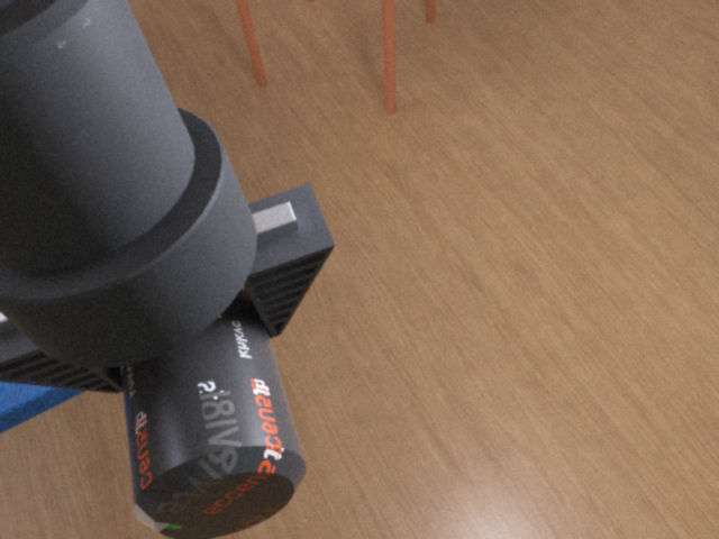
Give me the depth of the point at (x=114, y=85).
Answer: Roughly 15.2 centimetres.
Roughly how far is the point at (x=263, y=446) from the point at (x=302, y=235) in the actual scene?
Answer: Roughly 7.3 centimetres.
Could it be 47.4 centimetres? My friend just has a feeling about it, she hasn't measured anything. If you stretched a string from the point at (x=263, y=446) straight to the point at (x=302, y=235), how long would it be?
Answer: Roughly 7.3 centimetres.
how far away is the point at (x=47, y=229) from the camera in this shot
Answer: Roughly 16.2 centimetres.
